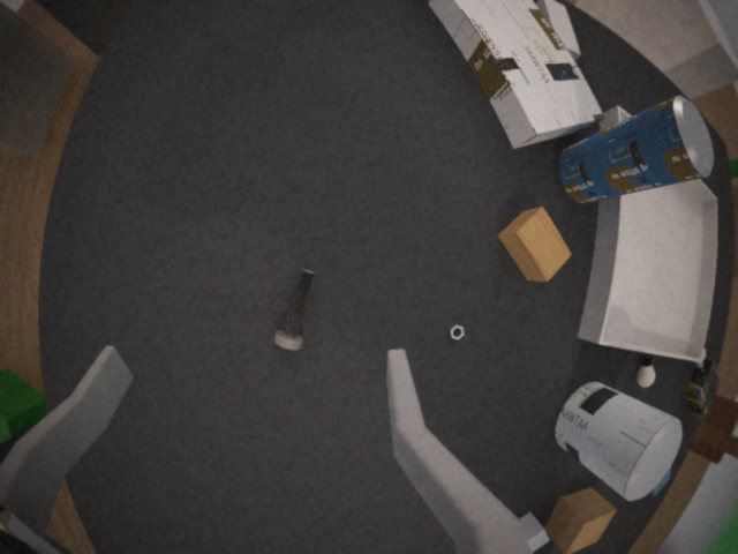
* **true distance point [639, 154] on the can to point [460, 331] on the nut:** 0.18 m
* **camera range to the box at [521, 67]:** 0.183 m
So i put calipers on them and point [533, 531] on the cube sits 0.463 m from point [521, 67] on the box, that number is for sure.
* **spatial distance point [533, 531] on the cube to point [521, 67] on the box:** 0.463 m
